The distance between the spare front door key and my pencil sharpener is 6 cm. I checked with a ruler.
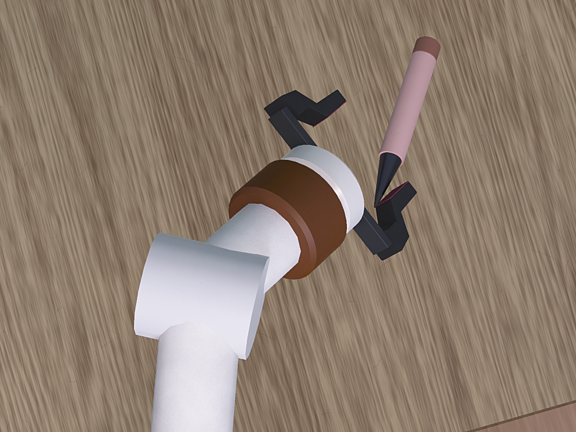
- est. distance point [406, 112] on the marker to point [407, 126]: 1 cm
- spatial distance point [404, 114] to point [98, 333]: 89 cm
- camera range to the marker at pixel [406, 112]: 139 cm
